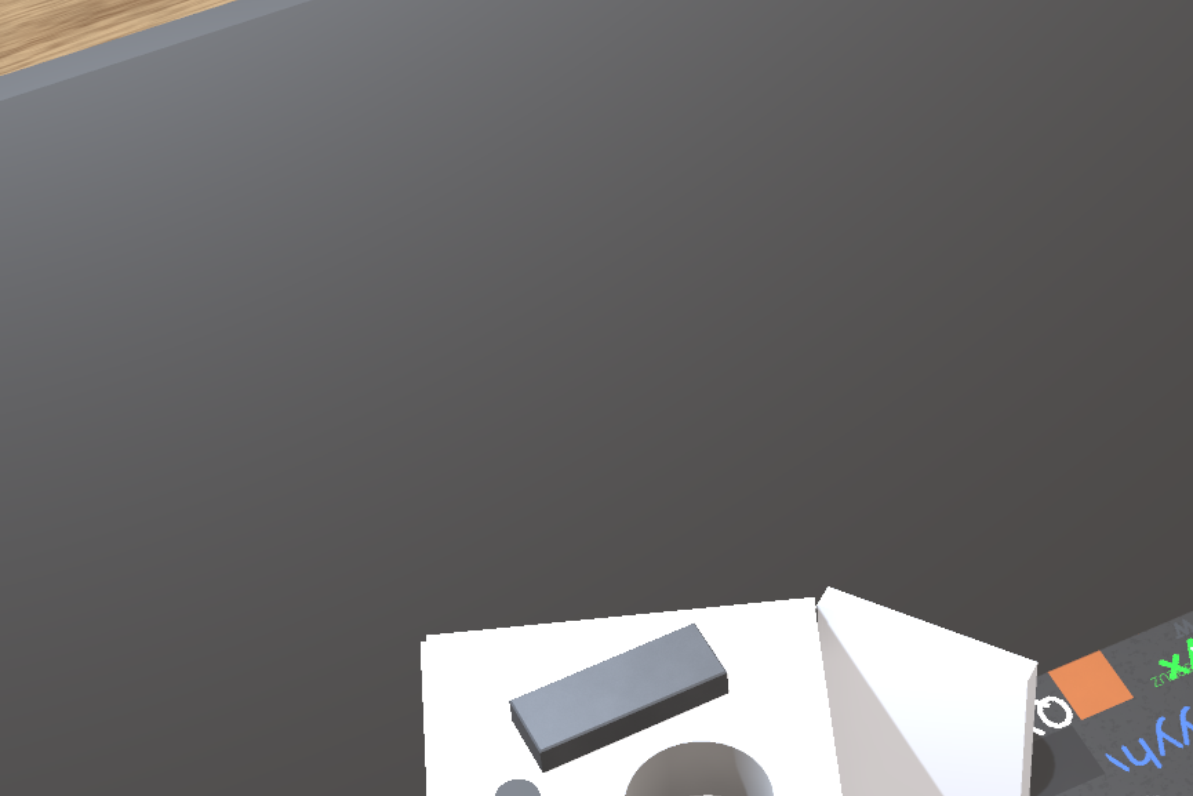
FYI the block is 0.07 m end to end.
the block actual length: 0.07 m
